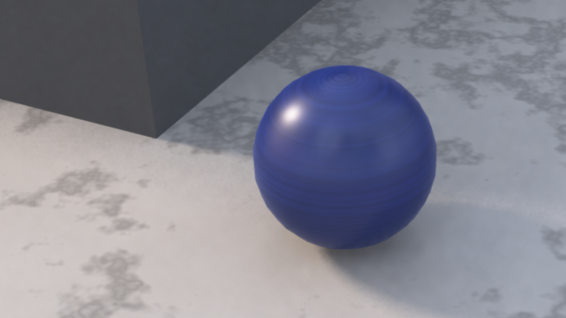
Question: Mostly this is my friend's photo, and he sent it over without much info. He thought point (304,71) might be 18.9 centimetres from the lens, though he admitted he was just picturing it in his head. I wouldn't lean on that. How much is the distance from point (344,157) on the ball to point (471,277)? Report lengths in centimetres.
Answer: Around 4.3 centimeters

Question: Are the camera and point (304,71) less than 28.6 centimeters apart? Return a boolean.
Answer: False

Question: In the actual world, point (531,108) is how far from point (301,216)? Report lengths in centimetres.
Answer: Around 10 centimeters

